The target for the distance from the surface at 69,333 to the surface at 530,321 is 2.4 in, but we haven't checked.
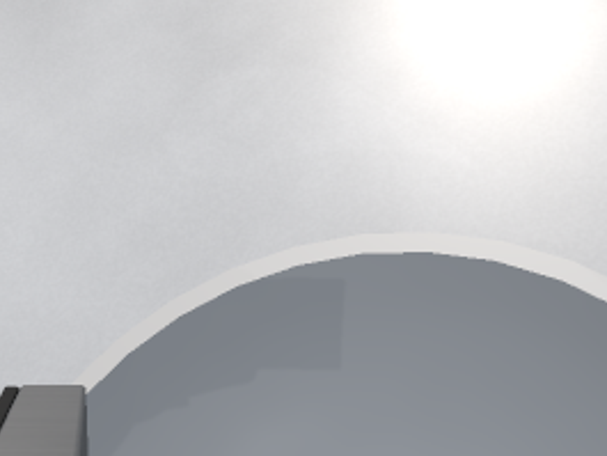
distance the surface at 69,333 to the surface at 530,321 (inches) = 3.2
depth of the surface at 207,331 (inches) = 6.1
